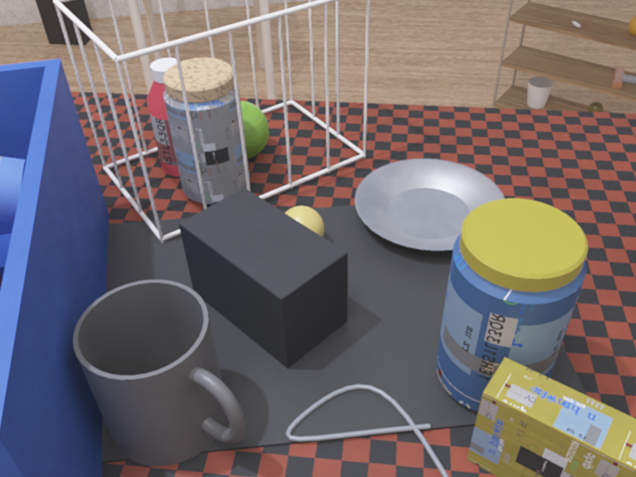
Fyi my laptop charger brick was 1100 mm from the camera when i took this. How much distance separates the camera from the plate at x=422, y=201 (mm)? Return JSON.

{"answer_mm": 662}

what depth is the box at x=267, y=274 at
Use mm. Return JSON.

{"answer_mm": 476}

